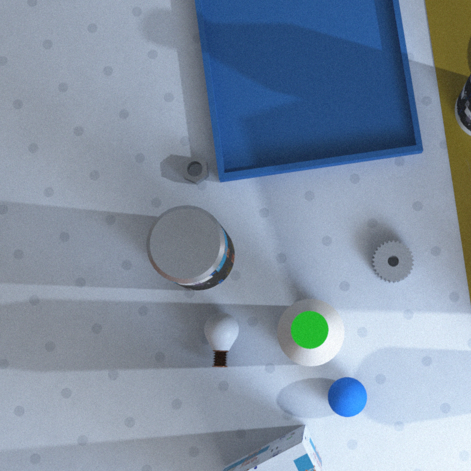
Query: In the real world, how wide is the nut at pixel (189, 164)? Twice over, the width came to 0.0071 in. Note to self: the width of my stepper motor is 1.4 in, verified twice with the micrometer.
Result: Roughly 1 in. The 0.0071 in figure must have the wrong number or unit.
